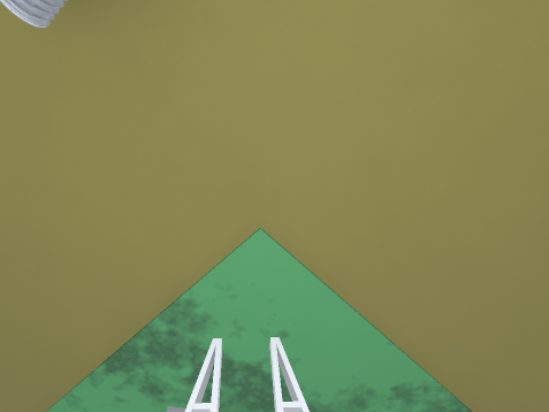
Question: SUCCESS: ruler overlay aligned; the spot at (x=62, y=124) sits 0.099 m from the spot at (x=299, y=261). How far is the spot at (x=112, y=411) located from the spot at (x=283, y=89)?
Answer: 0.184 m

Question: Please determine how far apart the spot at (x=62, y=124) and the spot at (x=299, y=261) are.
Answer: 0.099 m, going by the figure you gave.

